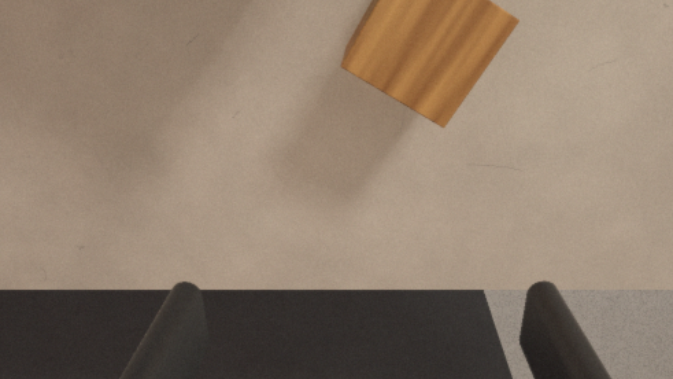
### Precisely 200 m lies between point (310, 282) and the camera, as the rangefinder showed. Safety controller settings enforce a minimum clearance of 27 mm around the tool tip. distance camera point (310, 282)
It looks closer to 201 mm, so I'd double-check that 200 m.

